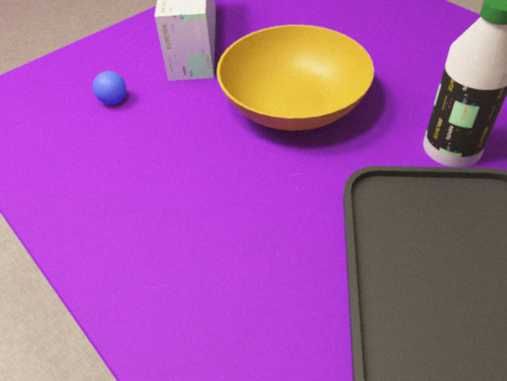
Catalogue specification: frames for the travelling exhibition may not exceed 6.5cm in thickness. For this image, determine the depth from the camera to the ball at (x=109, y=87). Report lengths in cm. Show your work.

True span ~ 3.8 cm
Edge pixels: (97, 76), (121, 99)
Span in pixels = sqrt((121 - 97)**2 + (99 - 76)**2) = 33 px
Focal length ~ 500 px
Distance = focal length * true span / span in pixels = 500 * 3.8 / 33 = 57.6 cm
